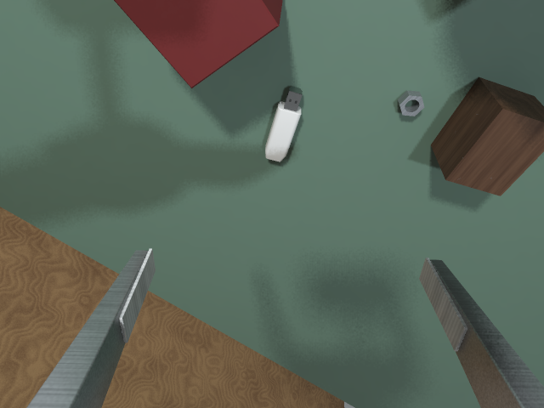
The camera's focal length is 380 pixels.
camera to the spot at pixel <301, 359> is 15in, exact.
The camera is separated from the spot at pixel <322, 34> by 6.7in.
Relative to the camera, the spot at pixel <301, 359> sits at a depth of 15in.
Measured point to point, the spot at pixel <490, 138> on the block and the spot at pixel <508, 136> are 0.3in apart.
